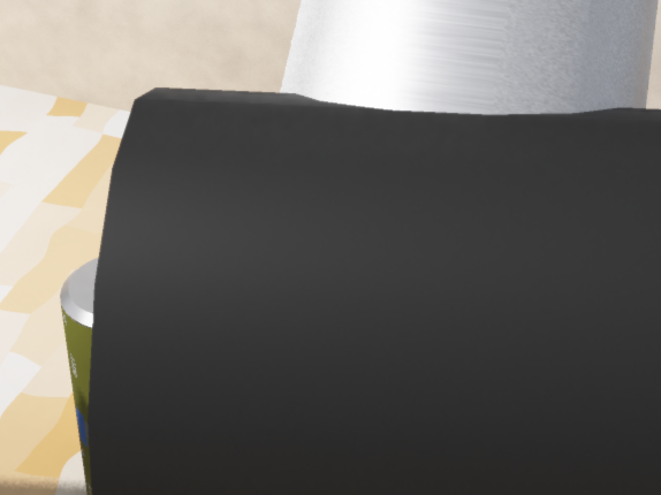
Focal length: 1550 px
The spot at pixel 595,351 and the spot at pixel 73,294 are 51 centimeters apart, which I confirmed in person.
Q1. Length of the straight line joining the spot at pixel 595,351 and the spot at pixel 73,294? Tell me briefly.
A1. 51 centimeters, going by the figure you gave.

